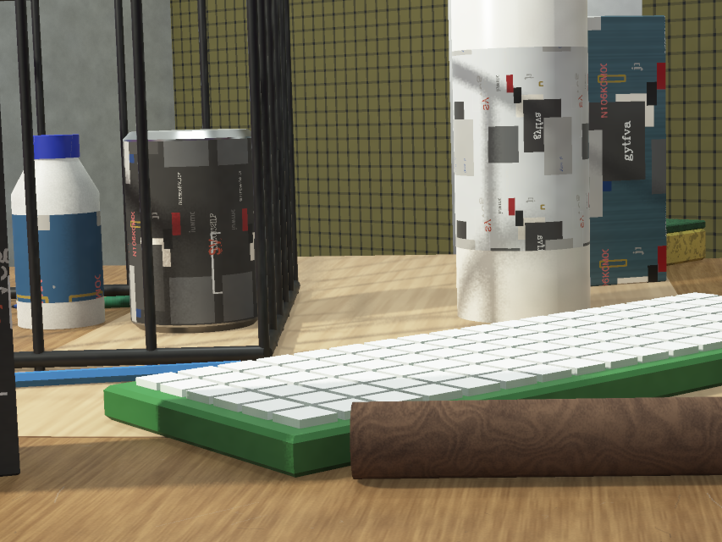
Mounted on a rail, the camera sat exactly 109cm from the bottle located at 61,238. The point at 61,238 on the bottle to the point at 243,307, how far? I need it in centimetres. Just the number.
14.8
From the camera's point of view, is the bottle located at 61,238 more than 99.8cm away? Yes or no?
yes
